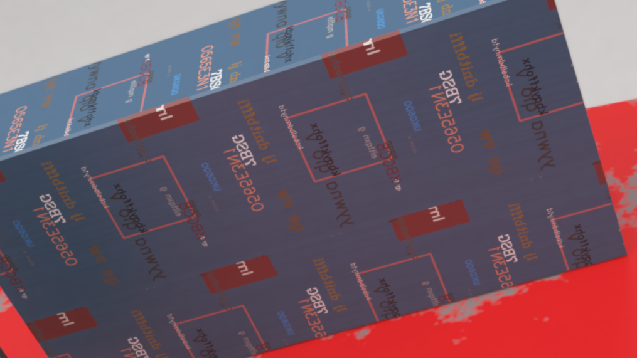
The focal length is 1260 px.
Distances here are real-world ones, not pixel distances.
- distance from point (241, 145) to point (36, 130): 5.7 cm.
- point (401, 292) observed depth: 36.5 cm.
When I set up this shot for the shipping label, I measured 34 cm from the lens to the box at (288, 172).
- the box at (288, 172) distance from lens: 34 cm.
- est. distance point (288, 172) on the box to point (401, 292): 5.4 cm.
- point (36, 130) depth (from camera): 34.2 cm.
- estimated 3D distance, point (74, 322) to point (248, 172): 7.6 cm.
